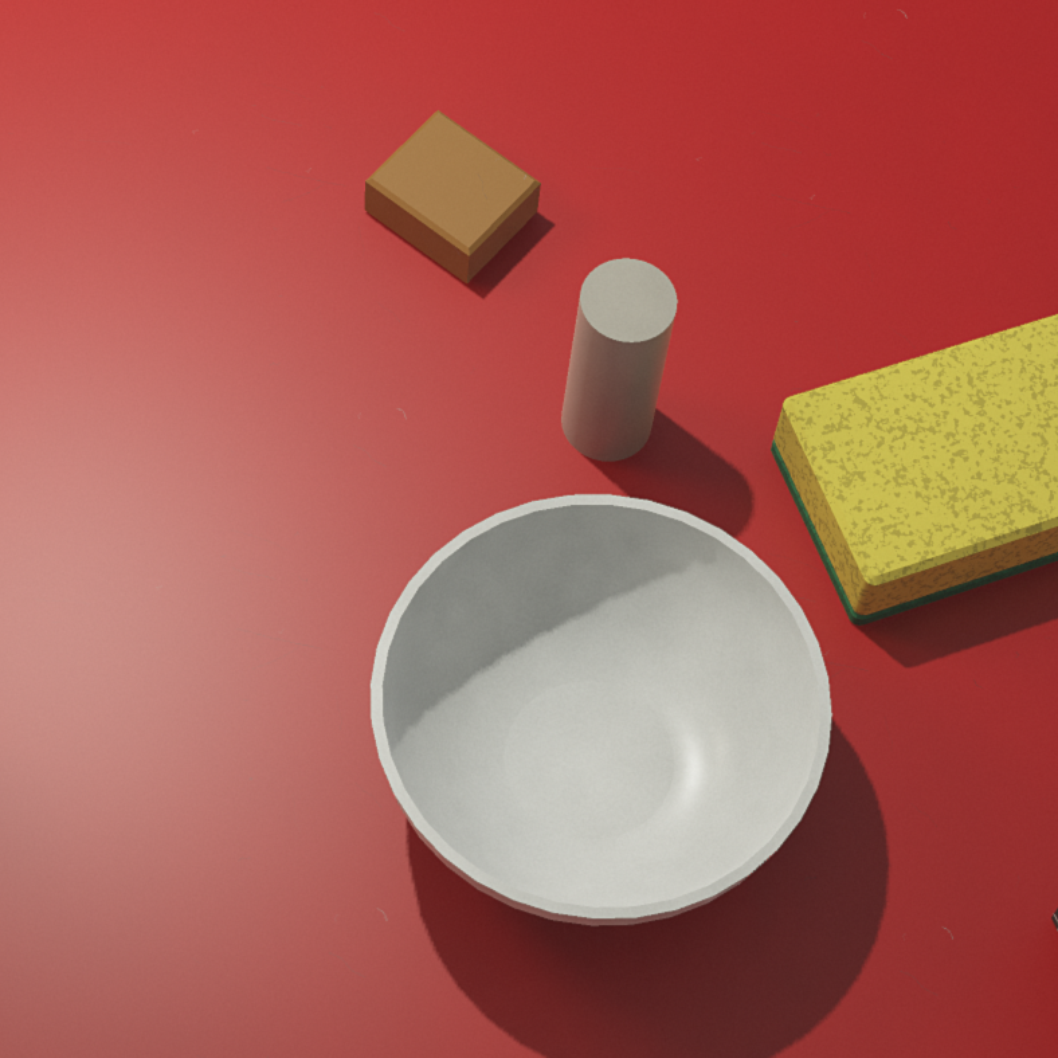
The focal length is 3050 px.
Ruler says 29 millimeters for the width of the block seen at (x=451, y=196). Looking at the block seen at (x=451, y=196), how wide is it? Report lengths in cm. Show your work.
Actual span = 2.9 cm (from the question)
Answer: 2.9 cm
